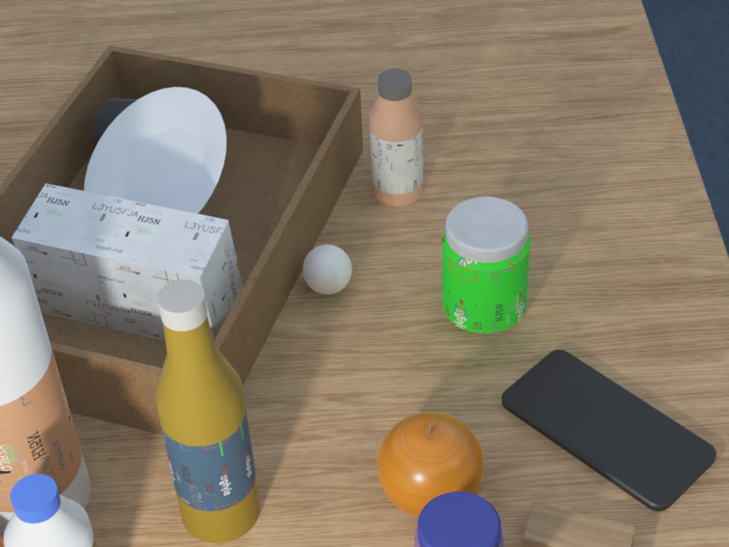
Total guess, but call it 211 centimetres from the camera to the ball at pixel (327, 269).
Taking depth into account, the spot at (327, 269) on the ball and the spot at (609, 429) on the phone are 27 centimetres apart.
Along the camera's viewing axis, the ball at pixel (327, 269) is 117 centimetres out.
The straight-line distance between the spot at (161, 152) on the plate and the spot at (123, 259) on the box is 18 centimetres.
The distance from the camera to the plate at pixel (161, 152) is 124 centimetres.
